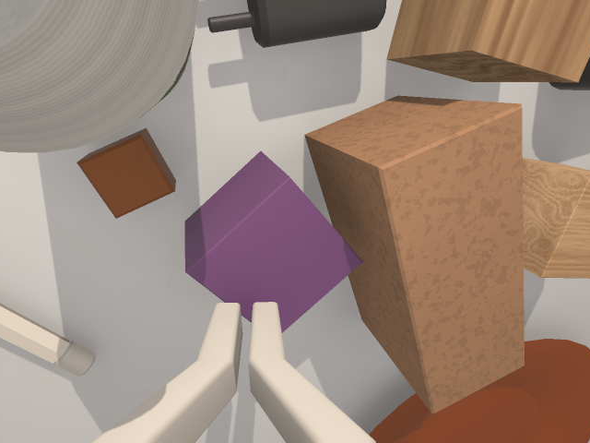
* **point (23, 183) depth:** 11.6 cm
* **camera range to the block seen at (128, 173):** 10.9 cm
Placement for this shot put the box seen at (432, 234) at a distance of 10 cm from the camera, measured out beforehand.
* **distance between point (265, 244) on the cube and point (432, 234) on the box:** 5 cm
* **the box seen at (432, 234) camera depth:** 10 cm
